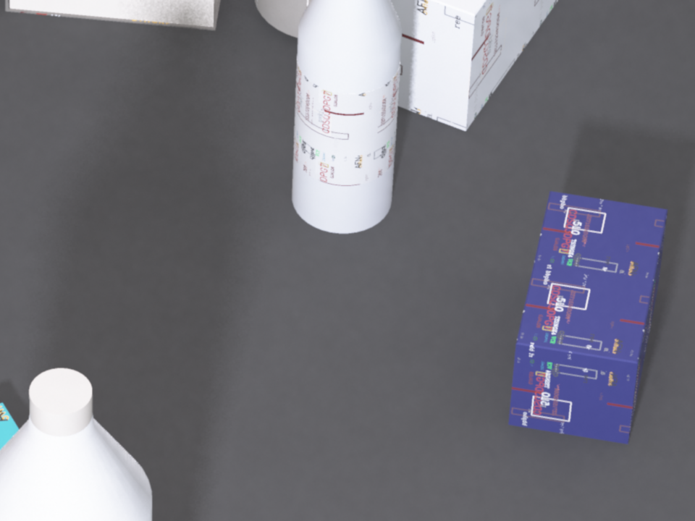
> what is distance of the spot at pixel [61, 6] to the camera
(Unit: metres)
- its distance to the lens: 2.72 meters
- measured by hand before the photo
2.72 meters
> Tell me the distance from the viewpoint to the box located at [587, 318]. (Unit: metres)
approx. 2.46 meters
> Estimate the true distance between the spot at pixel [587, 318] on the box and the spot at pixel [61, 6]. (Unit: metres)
approx. 0.45 meters
